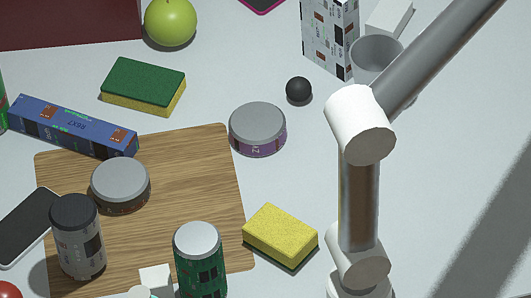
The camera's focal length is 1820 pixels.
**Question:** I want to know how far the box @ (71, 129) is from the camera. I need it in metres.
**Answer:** Its depth is about 2.67m.

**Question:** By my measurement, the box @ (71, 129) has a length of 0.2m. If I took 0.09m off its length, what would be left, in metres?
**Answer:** Going by the figure you gave, it's 0.11m.

